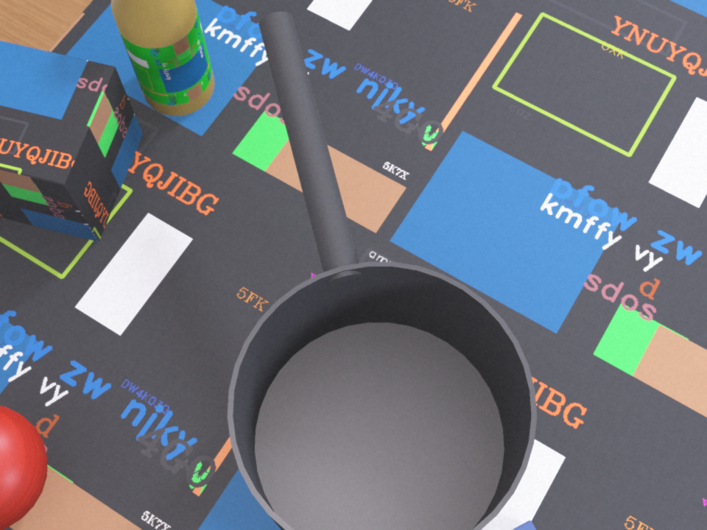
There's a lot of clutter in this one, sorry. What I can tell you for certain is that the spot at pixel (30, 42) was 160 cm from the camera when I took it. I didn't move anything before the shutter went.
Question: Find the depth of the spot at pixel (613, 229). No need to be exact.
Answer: 69 cm

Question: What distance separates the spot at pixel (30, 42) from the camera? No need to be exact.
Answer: 160 cm

